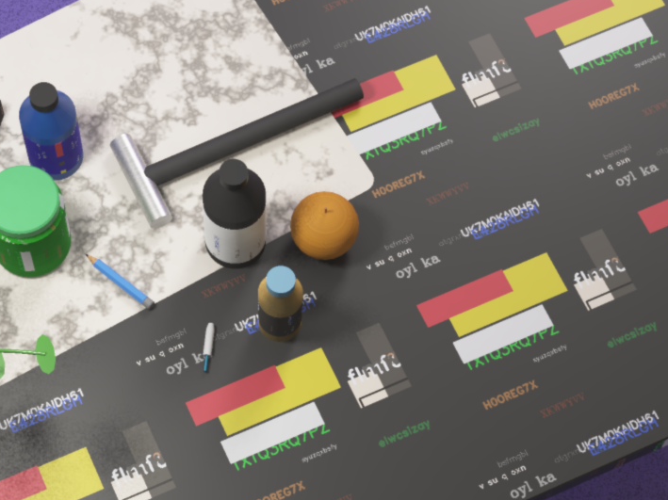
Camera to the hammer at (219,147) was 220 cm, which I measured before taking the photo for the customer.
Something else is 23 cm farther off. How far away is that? 243 cm
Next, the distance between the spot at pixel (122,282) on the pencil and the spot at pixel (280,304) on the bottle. 20 cm
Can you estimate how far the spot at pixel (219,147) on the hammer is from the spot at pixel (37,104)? 22 cm
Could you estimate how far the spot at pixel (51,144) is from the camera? 212 cm
